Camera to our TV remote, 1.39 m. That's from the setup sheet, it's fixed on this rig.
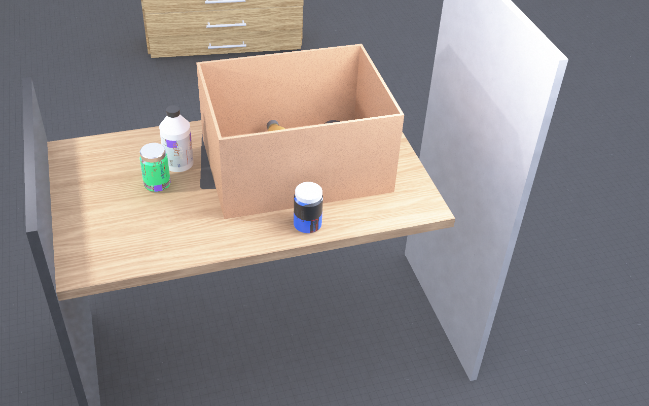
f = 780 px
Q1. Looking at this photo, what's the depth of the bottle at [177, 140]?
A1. Close to 1.77 m.

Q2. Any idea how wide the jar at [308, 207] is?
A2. About 0.06 m.

